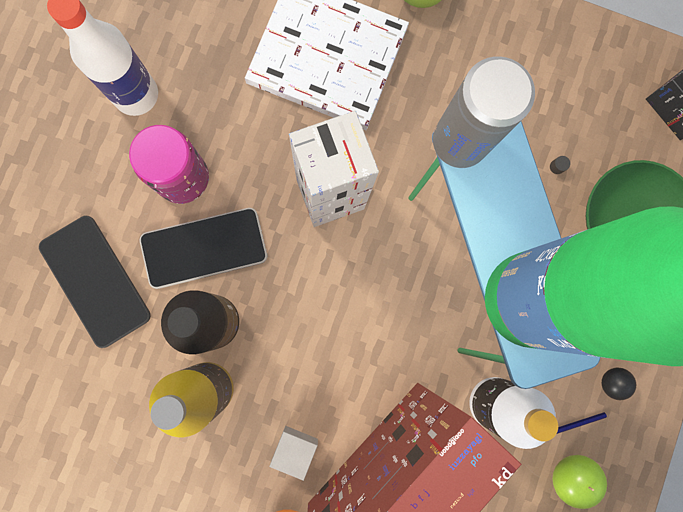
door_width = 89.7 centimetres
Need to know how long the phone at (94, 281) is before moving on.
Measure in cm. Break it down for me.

Depth ≈ 79.1 cm
Edge pixels: (62, 228), (126, 334)
Apparent size = √((126 − 62)² + (334 − 228)²) = 124 px
Focal length ≈ 640 px
Physical size = depth × apparent size / focal length = 79.1 × 124 / 640 = 15.3 cm
